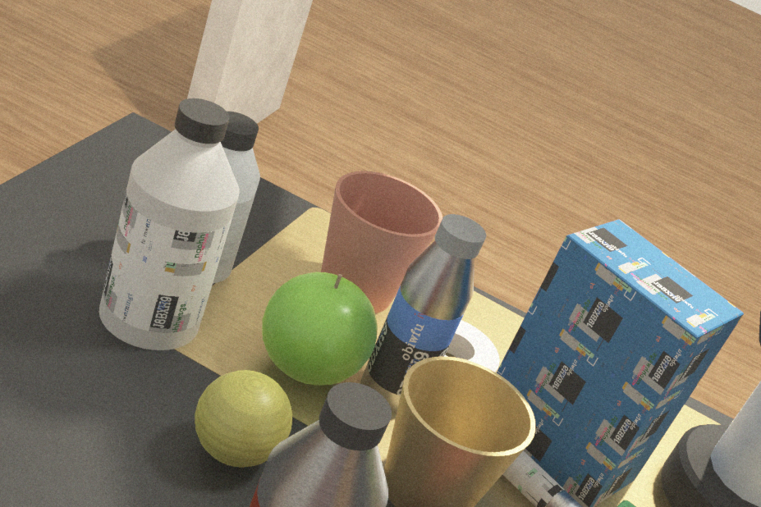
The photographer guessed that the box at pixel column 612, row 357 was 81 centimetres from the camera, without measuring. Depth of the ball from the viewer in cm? 60.5 cm
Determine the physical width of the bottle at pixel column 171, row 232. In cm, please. 6.4 cm
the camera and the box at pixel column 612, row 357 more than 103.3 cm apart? no
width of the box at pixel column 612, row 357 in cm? 11.9 cm
